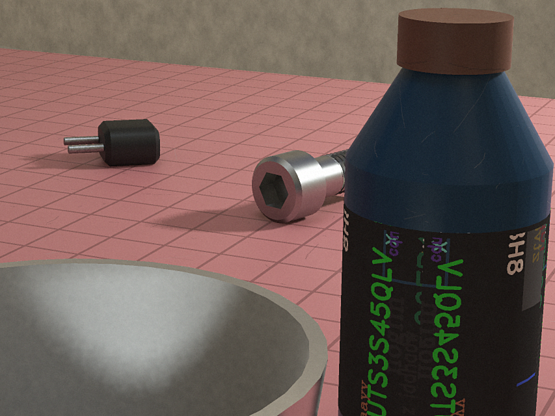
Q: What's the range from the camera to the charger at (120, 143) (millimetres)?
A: 684
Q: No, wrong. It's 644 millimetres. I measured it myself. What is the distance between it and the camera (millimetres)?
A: 644
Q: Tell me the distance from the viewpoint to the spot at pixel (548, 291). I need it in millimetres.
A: 483
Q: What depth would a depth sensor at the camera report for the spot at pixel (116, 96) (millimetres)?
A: 824
